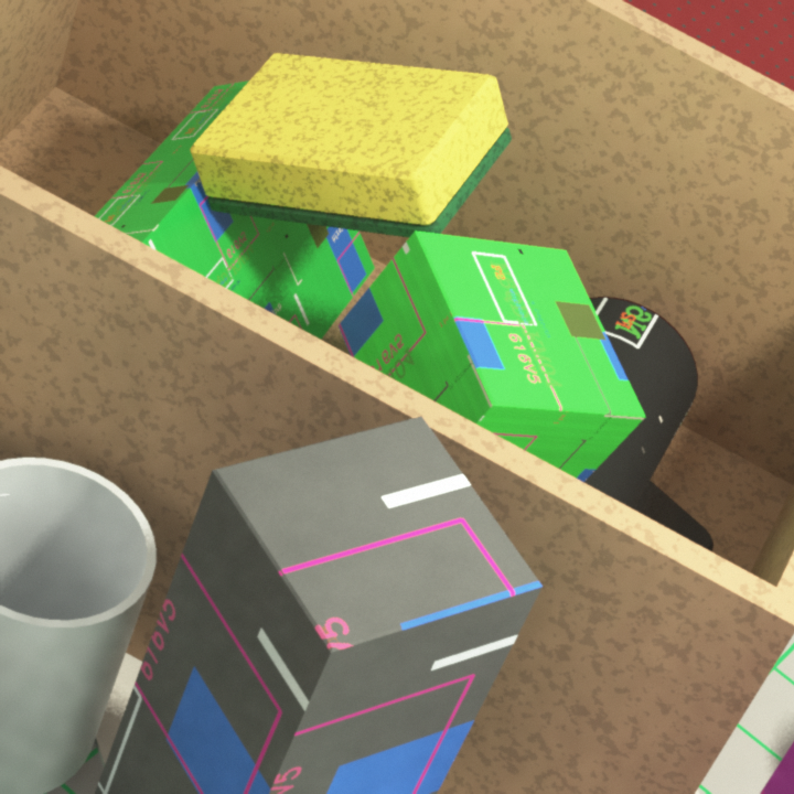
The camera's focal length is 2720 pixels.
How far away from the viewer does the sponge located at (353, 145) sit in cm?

97.6 cm

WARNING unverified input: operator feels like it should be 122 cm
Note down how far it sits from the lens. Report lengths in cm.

97.6 cm

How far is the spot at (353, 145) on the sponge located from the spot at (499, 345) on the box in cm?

9.6 cm

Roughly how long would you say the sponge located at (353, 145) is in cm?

10.8 cm

